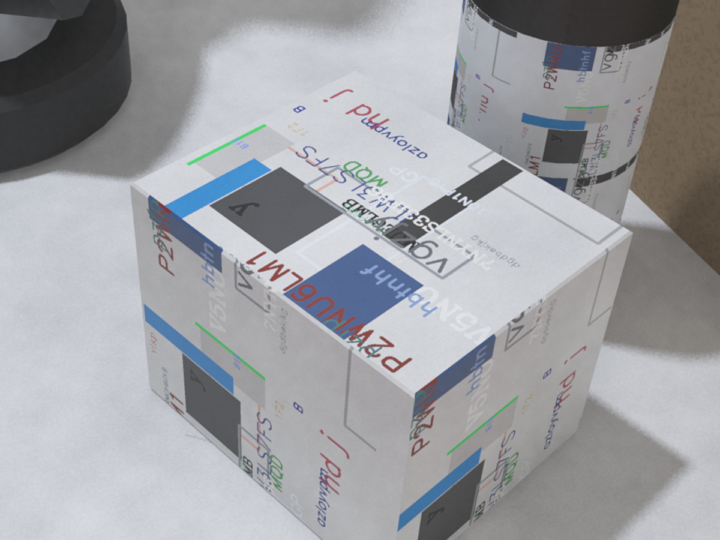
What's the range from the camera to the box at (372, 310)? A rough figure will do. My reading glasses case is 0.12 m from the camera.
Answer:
approximately 0.3 m
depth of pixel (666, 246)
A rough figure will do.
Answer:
approximately 0.46 m
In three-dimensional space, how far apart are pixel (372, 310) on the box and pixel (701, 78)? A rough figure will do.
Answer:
approximately 0.2 m
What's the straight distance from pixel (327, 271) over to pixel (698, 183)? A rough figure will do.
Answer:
approximately 0.2 m
